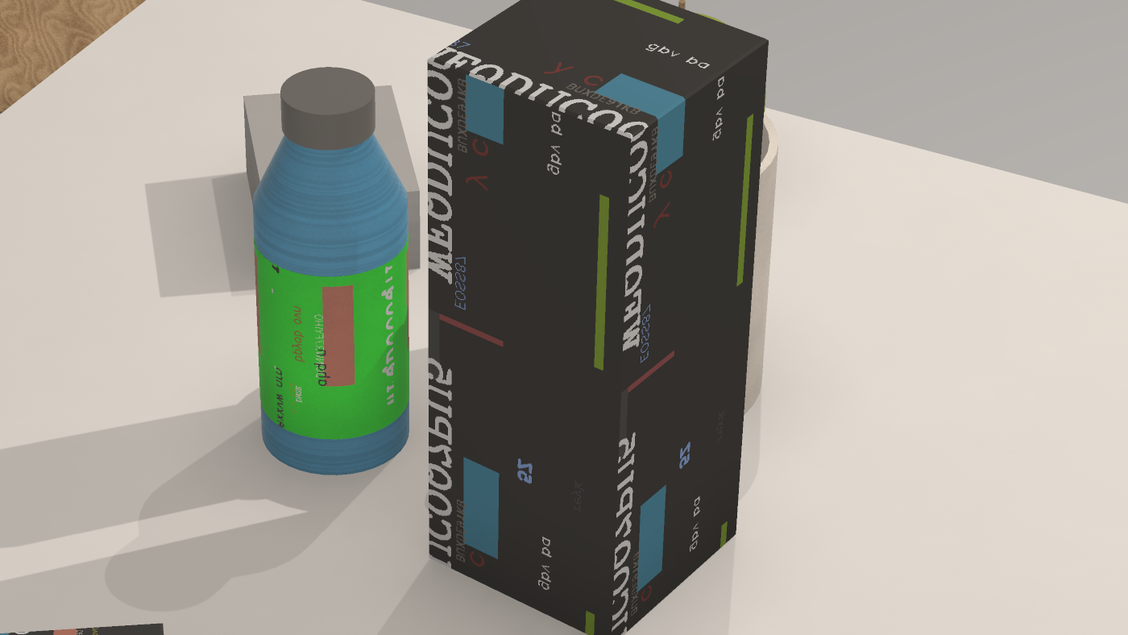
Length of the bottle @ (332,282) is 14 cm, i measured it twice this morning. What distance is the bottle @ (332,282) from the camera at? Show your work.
Actual span: about 14.0 cm (given)
Edge pixels: (326, 67), (336, 474)
Apparent span = sqrt((336 - 326)^2 + (474 - 67)^2) = 407 px
Focal length: about 3180 px
Depth = focal length * actual span / apparent span = 3180 * 14.0 / 407 = 109.4 cm
